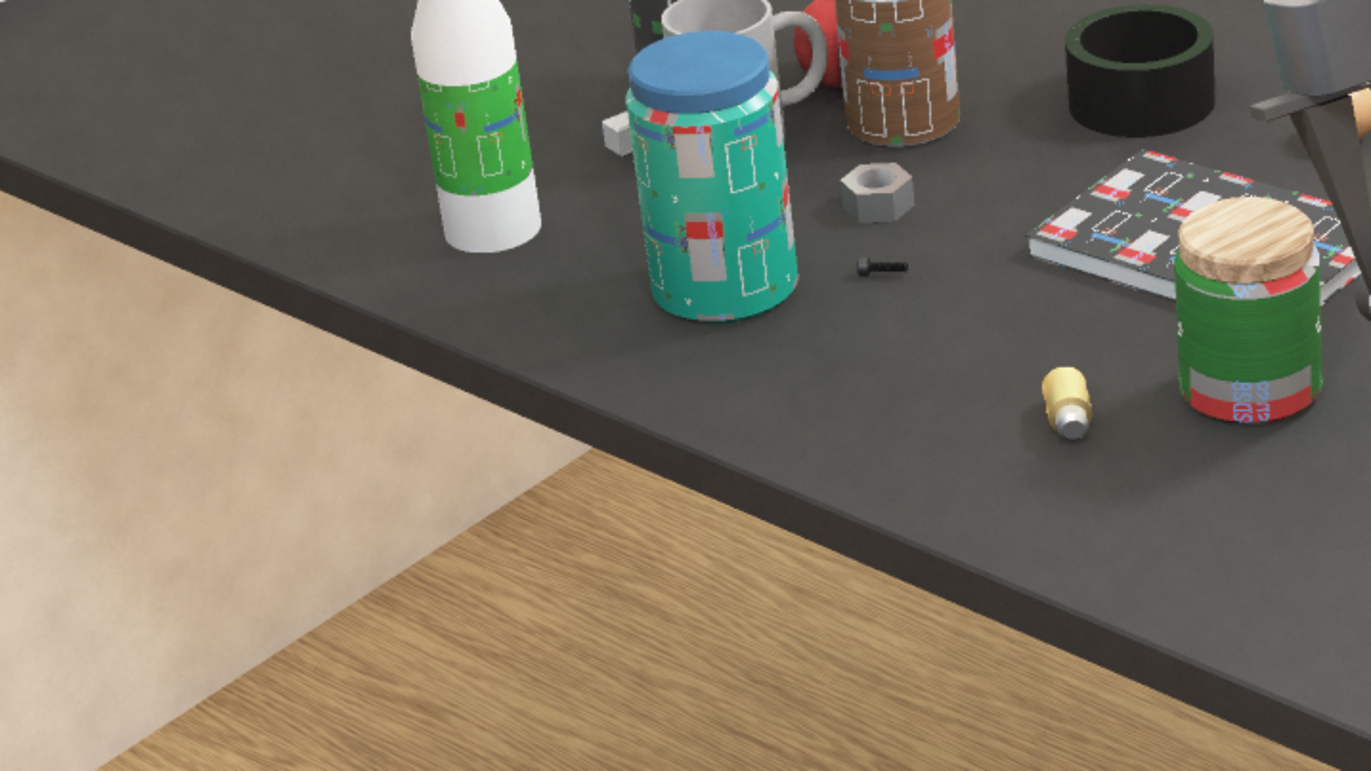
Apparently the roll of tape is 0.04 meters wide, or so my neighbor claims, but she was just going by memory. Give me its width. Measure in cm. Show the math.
Distance ≈ 209.3 cm
Endpoints: (1068, 73), (1213, 68)
Size in the image = √((1213 - 1068)² + (73 - 68)²) = 145 px
Focal length ≈ 3290 px
Actual size = distance · size in the image / focal length = 209.3 · 145 / 3290 = 9.2 cm
